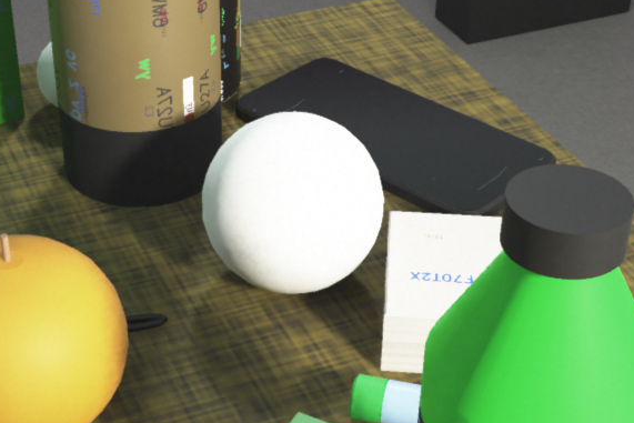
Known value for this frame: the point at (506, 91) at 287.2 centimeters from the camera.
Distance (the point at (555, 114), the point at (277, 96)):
192.9 centimeters
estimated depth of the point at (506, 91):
287.2 centimeters
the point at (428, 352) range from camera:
47.8 centimeters
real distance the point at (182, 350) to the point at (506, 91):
222.3 centimeters
